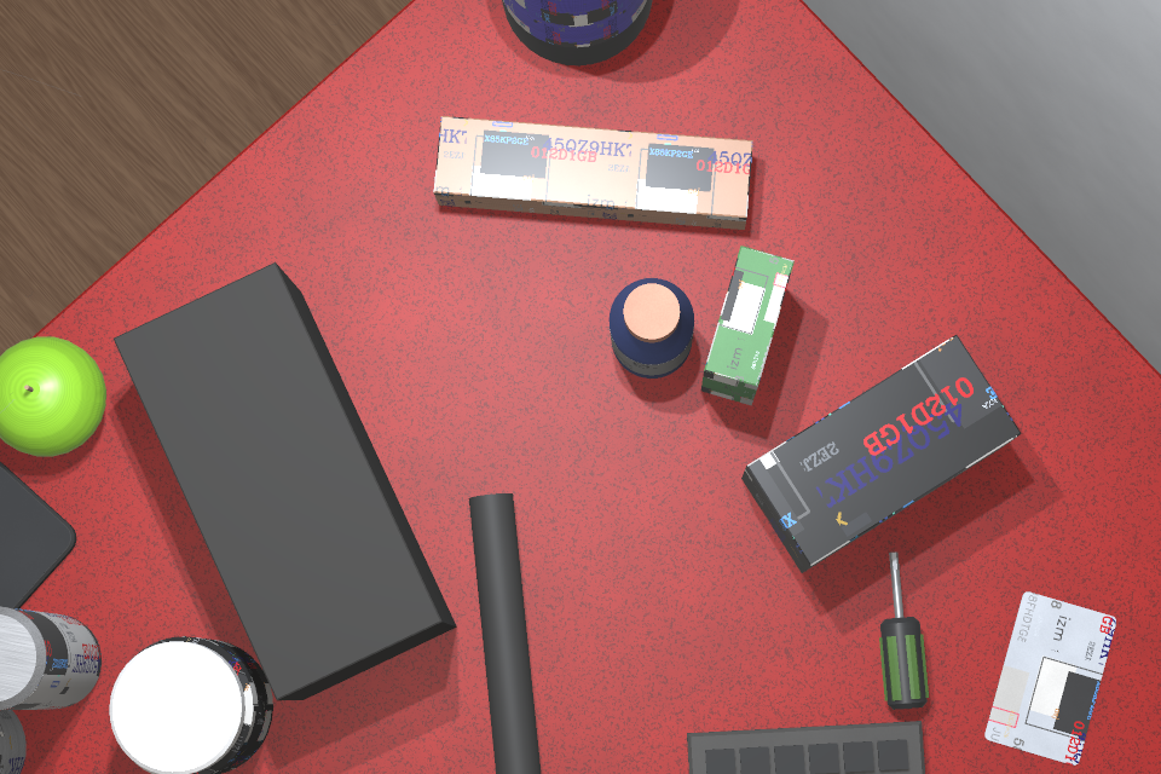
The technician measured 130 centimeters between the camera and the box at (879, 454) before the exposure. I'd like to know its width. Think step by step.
Distance from the camera = 130.0 cm, as given
Endpoints: (848, 403), (911, 503)
Apparent size = sqrt((911 - 848)**2 + (503 - 403)**2) = 118 px
Focal length ~ 2410 px
Real size = distance from the camera * apparent size / focal length = 130.0 * 118 / 2410 = 6.4 cm
